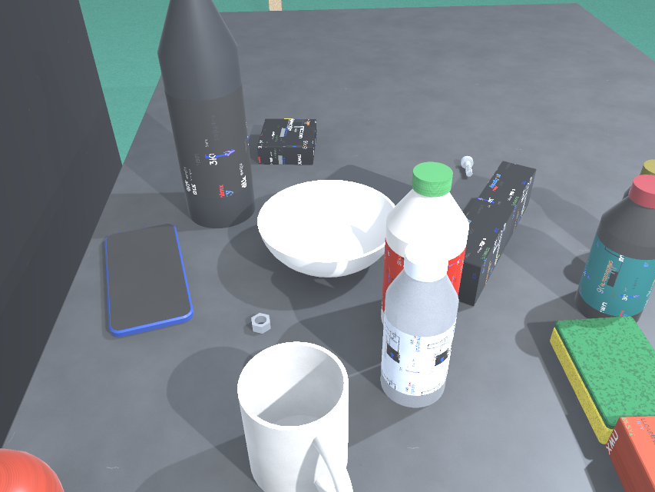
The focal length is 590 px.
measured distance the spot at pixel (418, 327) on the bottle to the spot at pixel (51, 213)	0.88 meters
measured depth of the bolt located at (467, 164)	0.732 meters
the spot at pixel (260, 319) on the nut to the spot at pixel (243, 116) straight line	0.211 meters
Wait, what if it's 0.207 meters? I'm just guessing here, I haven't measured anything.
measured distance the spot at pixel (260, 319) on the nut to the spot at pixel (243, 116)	0.211 meters
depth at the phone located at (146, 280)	0.574 meters
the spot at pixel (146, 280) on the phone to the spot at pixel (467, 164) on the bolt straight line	0.407 meters
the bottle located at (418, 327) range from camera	0.407 meters
